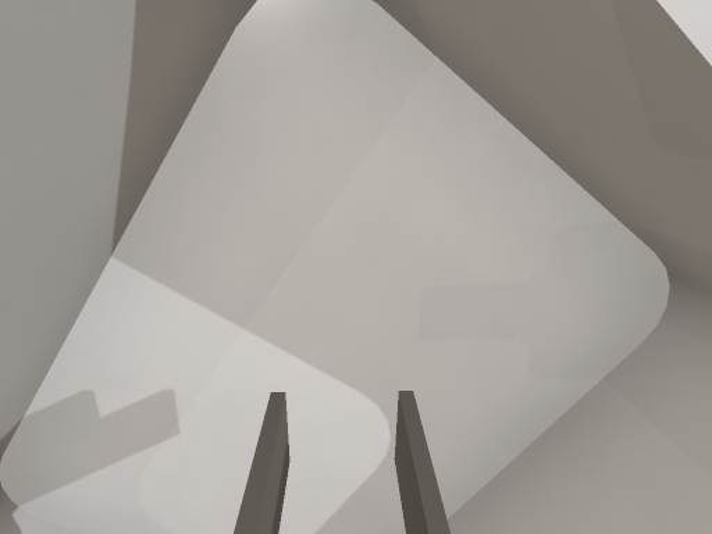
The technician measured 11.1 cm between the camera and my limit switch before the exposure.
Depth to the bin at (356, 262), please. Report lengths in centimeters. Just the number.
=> 15.1
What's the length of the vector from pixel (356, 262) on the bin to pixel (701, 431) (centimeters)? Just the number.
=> 13.9
